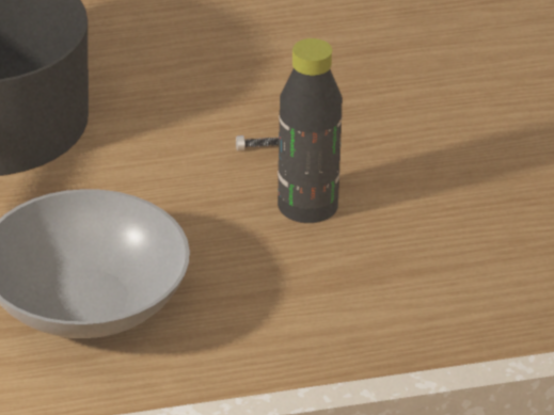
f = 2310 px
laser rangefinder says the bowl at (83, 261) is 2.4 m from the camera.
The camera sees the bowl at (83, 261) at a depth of 2.4 m.
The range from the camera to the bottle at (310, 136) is 2.39 m.
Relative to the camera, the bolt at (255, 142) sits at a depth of 2.56 m.
